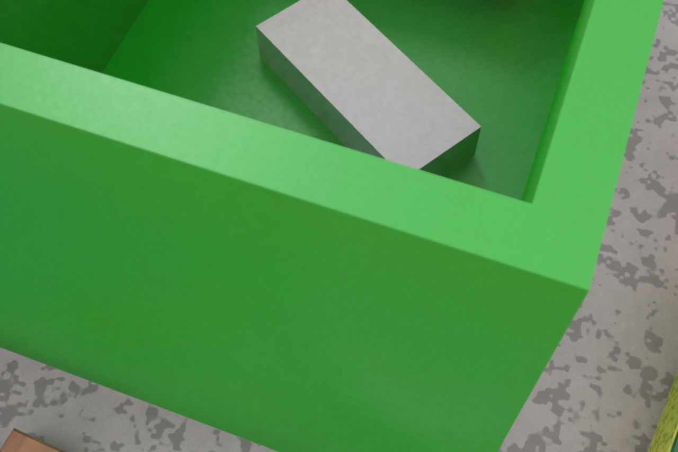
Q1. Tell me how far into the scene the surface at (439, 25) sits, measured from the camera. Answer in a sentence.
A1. The camera is separated from the surface at (439, 25) by 371 millimeters.

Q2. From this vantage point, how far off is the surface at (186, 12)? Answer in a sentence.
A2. Relative to the camera, the surface at (186, 12) sits at a depth of 376 millimeters.

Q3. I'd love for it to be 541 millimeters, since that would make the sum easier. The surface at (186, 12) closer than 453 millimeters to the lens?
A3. Yes.

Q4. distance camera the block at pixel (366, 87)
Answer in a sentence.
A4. The range from the camera to the block at pixel (366, 87) is 332 millimeters.

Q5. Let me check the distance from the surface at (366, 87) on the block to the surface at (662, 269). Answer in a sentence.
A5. The 3D distance between the surface at (366, 87) on the block and the surface at (662, 269) comes to 128 millimeters.

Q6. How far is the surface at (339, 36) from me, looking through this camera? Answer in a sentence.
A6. Seen from the camera, the surface at (339, 36) lies at a depth of 344 millimeters.

